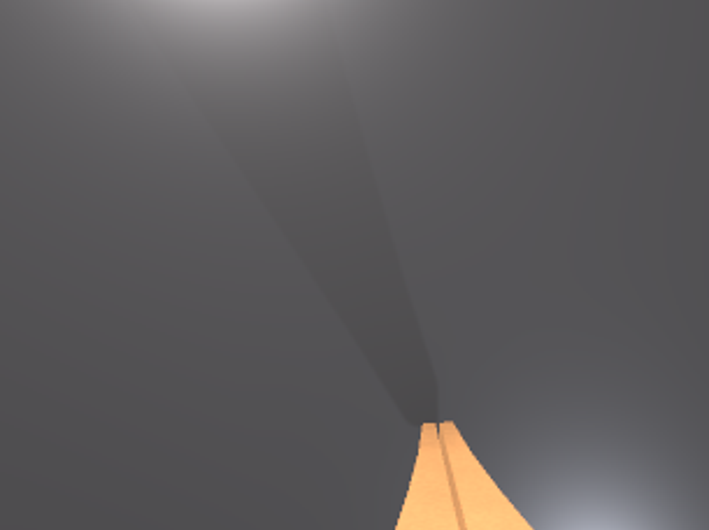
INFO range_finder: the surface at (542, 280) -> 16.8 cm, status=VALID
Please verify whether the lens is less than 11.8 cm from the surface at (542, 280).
No
